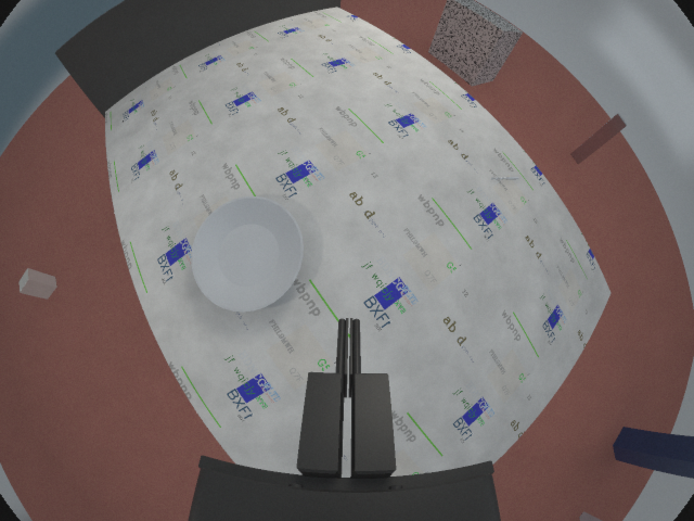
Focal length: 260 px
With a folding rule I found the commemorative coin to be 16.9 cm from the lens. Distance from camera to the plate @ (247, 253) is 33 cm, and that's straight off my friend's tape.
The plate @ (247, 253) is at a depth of 33 cm.
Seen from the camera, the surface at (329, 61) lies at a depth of 45 cm.
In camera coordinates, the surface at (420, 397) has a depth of 30.4 cm.
